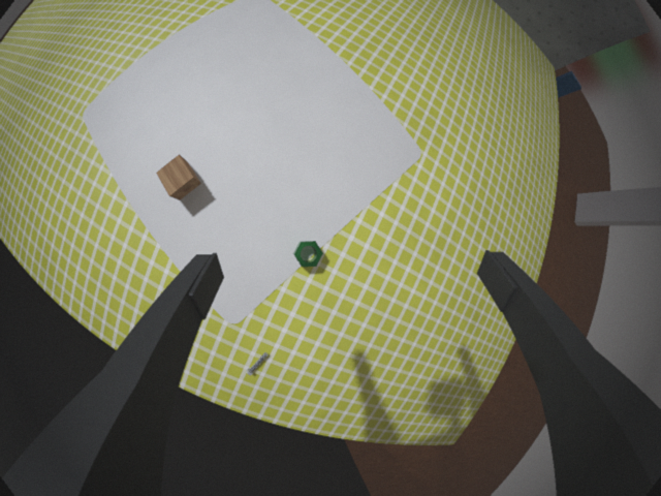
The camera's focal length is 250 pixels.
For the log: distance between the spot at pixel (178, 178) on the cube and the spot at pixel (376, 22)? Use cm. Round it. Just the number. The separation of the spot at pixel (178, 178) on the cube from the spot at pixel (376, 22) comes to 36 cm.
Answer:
36
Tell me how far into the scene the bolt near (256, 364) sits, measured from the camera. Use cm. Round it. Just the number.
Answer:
25
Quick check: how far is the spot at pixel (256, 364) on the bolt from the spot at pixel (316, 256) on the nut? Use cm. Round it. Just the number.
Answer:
14
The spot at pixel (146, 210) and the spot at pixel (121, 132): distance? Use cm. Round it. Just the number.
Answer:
11
